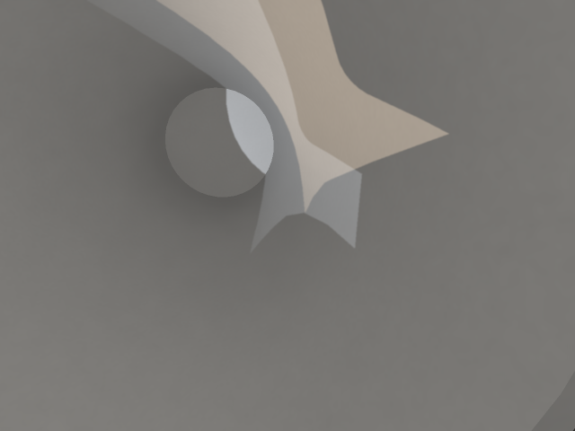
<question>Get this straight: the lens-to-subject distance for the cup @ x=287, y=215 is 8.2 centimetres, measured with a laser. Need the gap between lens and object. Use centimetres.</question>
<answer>8.2 centimetres from the camera.</answer>
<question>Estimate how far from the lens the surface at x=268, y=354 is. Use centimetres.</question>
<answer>That's 4.6 centimetres.</answer>
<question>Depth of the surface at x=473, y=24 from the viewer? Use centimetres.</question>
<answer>2.2 centimetres from the camera.</answer>
